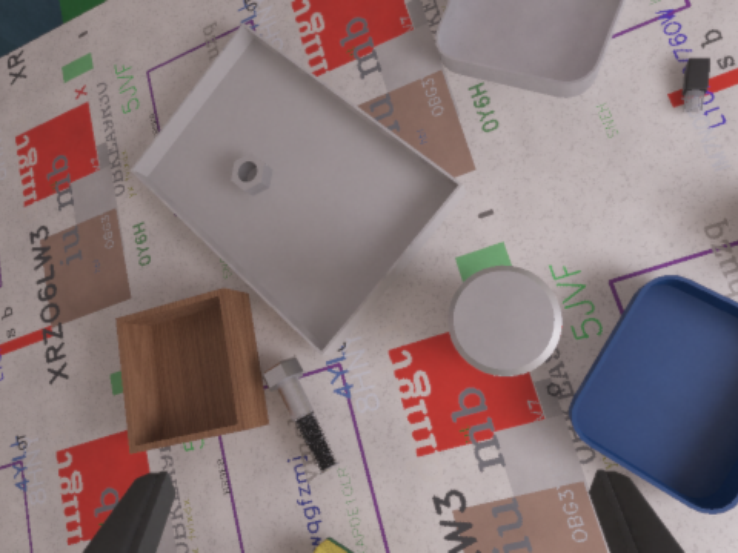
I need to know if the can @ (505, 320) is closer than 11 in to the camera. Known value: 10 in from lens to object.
yes
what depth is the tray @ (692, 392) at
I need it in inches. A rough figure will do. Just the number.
12
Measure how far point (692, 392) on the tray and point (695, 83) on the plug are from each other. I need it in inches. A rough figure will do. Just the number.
7
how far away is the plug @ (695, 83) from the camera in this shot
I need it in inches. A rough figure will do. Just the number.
13
